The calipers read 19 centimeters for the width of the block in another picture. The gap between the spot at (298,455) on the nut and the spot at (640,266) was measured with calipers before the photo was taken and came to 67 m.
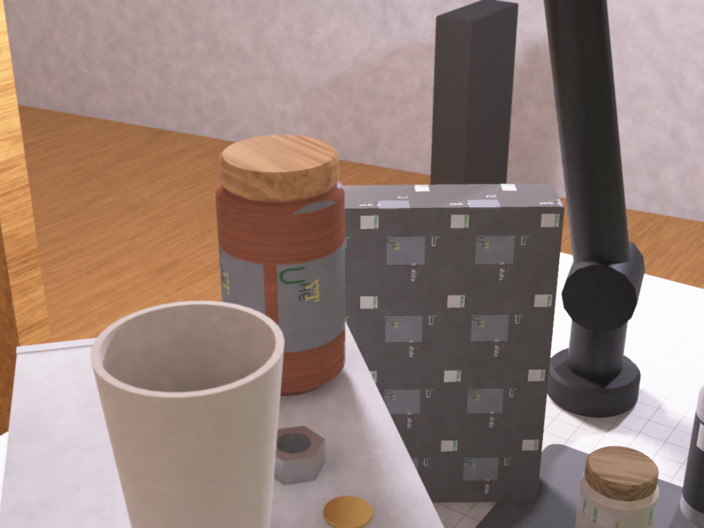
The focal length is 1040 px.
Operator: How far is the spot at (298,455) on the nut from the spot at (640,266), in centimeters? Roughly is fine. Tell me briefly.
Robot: 67 m can't be right. It looks like about 67 centimeters.
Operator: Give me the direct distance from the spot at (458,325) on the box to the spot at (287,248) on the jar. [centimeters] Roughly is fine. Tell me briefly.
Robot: I get 40 centimeters.
